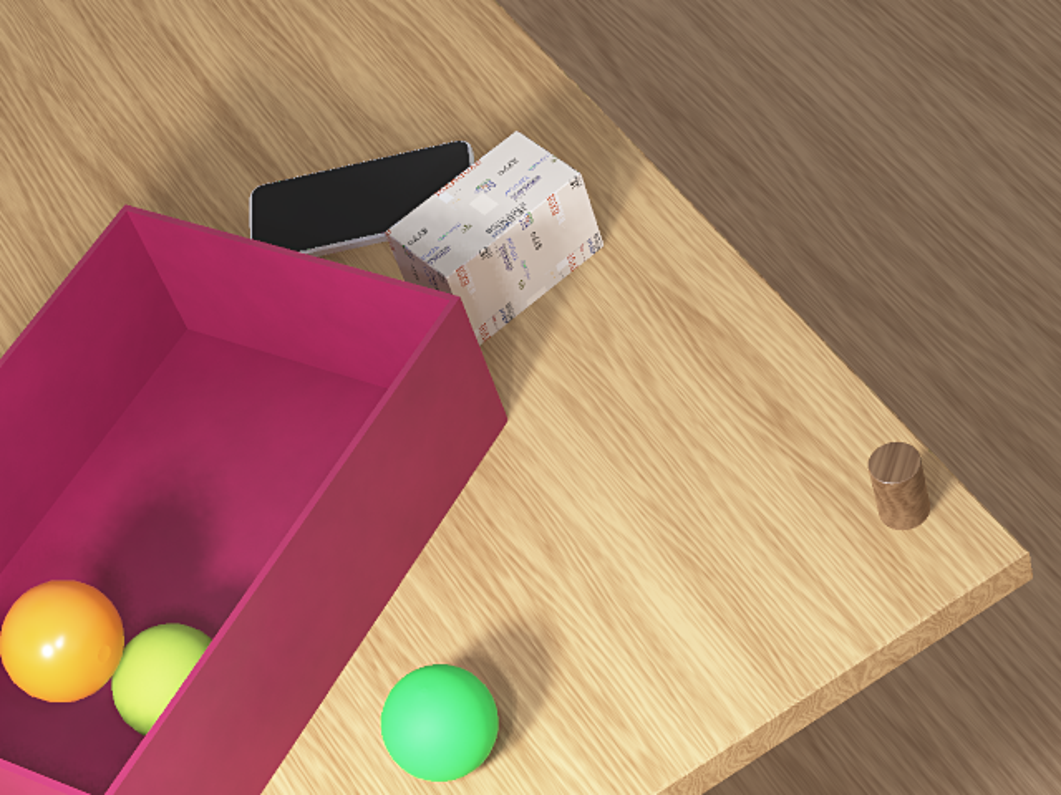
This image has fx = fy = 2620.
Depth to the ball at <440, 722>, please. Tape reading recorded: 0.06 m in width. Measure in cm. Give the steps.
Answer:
Real size ≈ 6.0 cm (your figure)
Edge pixels: (382, 722), (496, 722)
Size in the image = 496 - 382 = 114 px
Distance from the camera = focal length · real size / size in the image = 2620 · 6.0 / 114 = 137.9 cm
